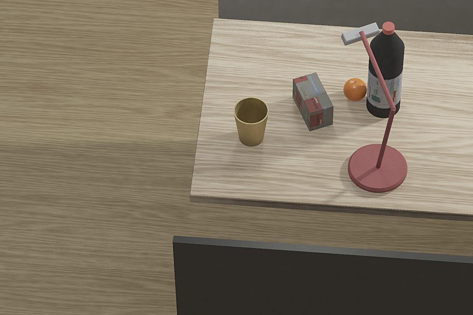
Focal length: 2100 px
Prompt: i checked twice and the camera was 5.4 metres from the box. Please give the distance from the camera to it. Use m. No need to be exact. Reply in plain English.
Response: The box sits 5.4 metres from the camera.

